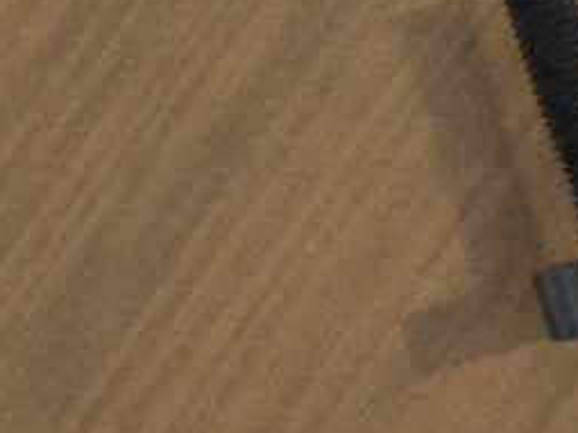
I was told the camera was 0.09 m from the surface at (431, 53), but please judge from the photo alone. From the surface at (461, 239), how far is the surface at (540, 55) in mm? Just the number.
29
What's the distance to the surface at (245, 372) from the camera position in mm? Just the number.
147
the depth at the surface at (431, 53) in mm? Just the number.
146
